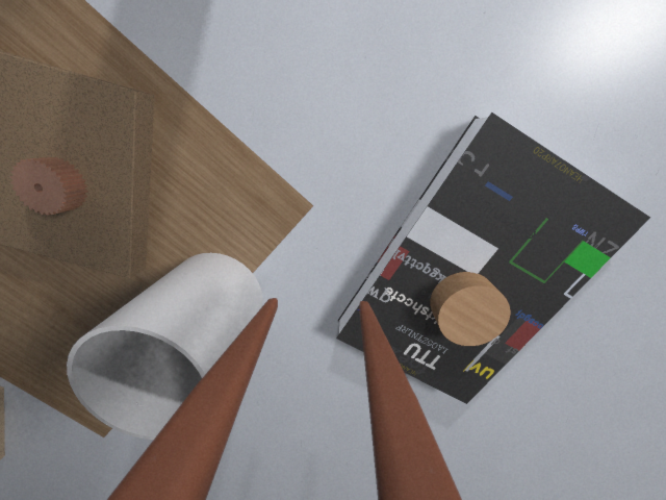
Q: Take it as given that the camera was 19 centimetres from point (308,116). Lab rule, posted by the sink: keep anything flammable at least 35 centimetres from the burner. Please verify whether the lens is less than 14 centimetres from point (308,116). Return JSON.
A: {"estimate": false}
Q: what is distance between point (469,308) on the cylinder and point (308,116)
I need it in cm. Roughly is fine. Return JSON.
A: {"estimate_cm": 16}
